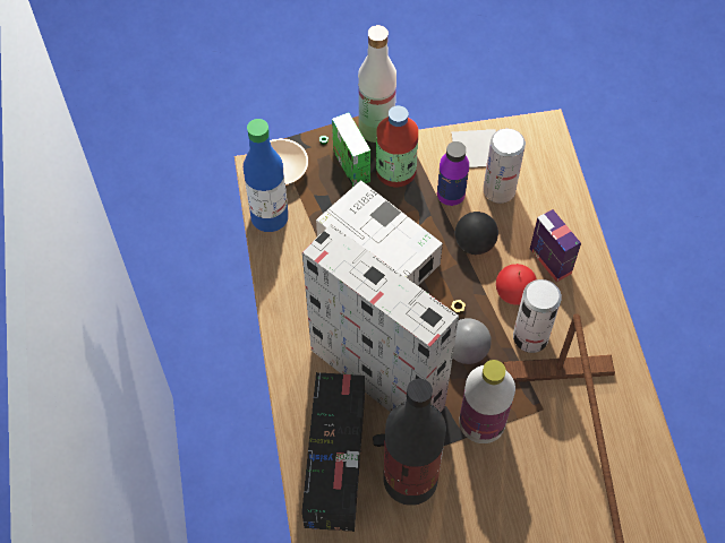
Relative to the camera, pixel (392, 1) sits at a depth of 11 feet.
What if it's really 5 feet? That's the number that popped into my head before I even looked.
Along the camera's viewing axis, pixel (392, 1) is 11 feet out.
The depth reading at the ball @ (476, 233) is 6 feet.
